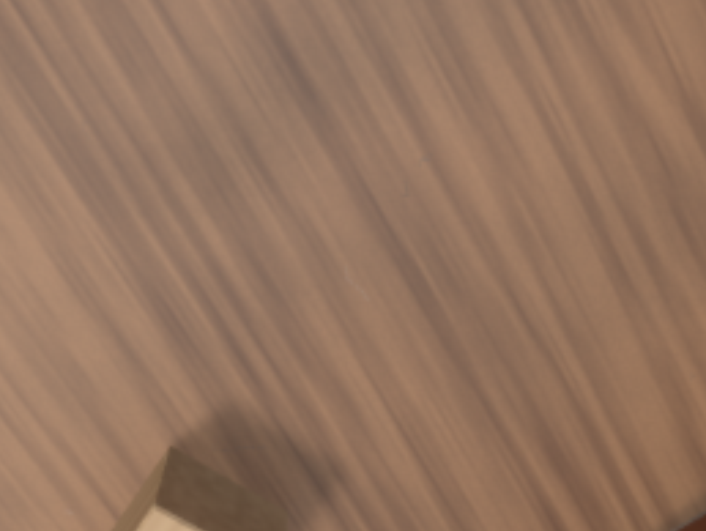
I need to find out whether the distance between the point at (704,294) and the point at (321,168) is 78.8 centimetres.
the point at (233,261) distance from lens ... 17.9 centimetres
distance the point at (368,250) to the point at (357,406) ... 2.7 centimetres
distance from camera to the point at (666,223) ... 17.8 centimetres
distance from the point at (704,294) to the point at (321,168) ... 6.4 centimetres
